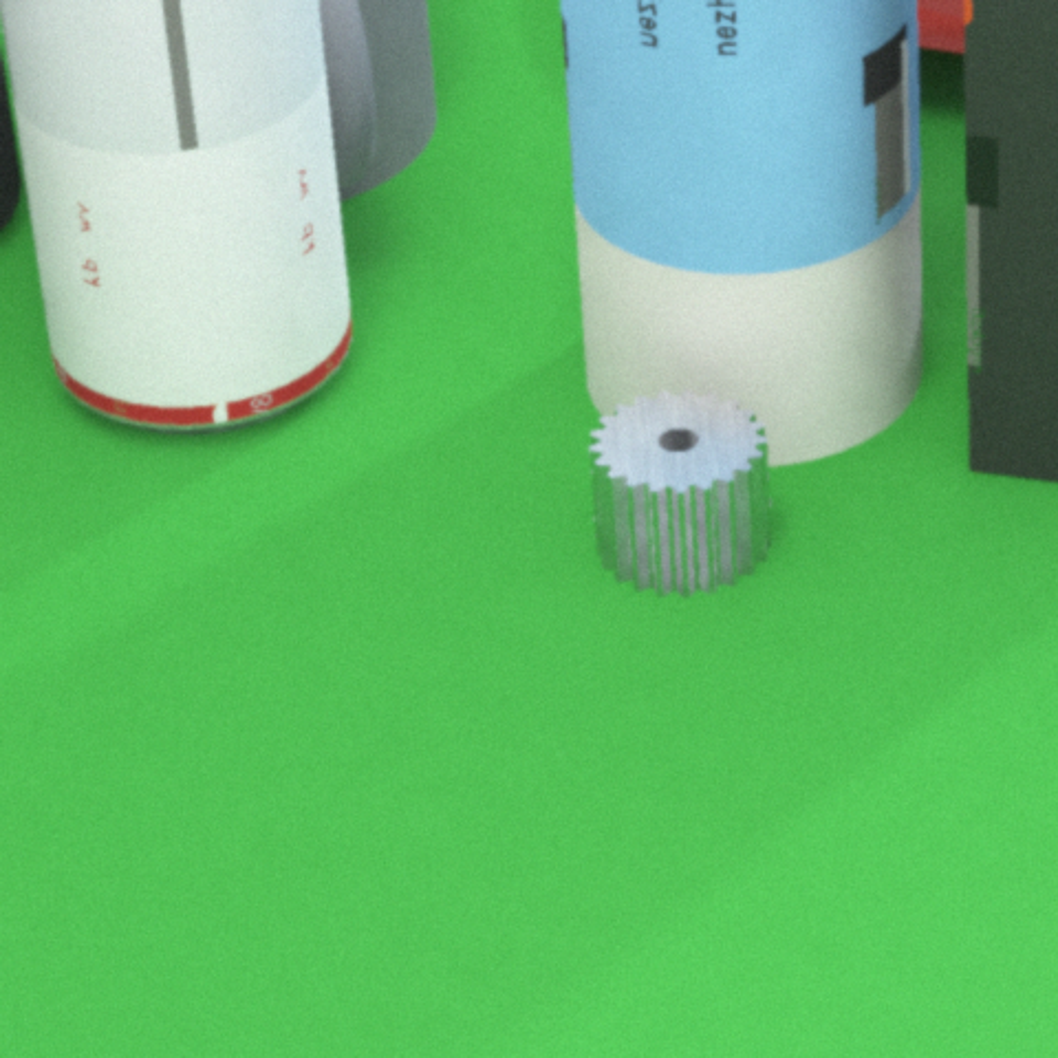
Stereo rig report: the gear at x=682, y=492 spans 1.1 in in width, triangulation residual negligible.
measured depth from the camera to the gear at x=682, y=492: 29.3 in
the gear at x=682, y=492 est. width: 1.1 in
